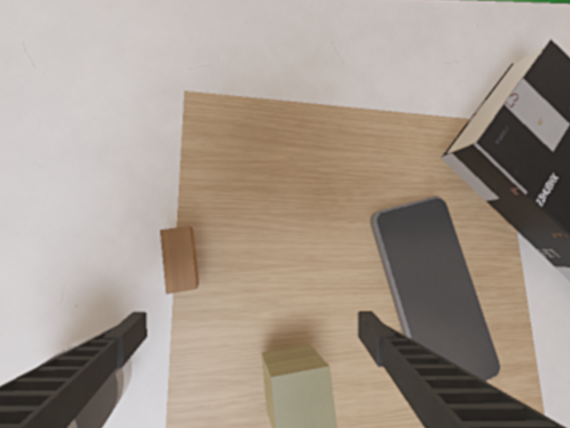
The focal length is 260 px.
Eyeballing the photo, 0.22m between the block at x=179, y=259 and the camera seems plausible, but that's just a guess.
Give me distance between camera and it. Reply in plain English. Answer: Maybe 0.158m.
